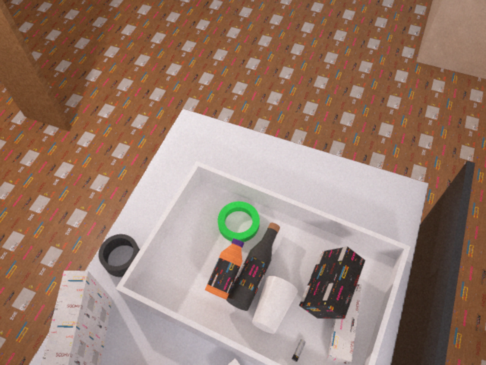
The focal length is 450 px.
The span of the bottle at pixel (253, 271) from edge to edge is 56mm.
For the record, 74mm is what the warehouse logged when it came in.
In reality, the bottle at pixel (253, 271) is 74mm wide.
